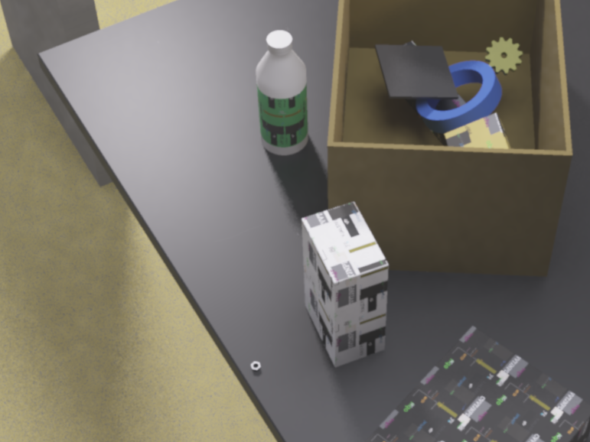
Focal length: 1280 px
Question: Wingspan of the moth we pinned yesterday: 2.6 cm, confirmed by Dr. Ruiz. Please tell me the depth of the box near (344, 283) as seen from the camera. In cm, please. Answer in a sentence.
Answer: The camera sees the box near (344, 283) at a depth of 133 cm.

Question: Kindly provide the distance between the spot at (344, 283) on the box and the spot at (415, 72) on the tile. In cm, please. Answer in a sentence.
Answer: Between the spot at (344, 283) on the box and the spot at (415, 72) on the tile, the distance is 39 cm.

